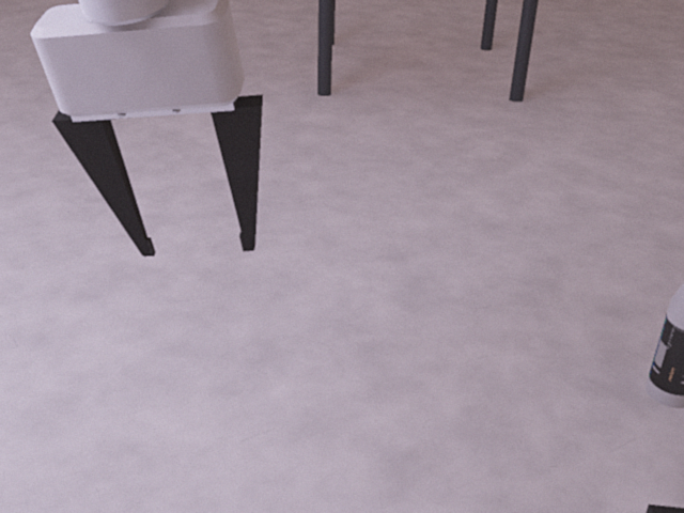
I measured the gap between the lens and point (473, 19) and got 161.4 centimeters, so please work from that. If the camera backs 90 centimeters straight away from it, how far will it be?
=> 251.4 centimeters
